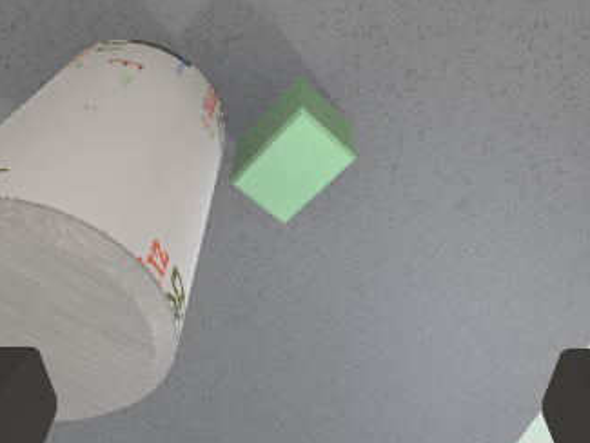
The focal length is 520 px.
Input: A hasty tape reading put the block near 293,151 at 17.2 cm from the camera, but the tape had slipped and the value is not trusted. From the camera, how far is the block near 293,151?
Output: The block near 293,151 sits about 18.2 cm away.
